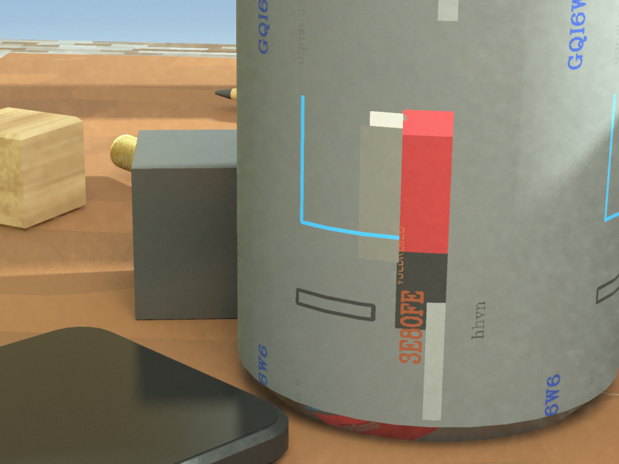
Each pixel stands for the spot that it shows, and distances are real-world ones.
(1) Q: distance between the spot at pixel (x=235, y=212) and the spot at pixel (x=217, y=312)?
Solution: 2.7 centimetres
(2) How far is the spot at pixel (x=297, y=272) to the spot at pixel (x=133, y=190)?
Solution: 7.3 centimetres
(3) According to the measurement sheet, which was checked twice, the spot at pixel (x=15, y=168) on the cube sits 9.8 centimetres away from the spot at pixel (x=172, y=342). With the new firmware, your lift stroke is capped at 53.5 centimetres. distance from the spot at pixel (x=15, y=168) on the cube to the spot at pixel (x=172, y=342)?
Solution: 9.8 centimetres
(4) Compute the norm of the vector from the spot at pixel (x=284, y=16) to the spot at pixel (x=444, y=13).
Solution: 3 centimetres
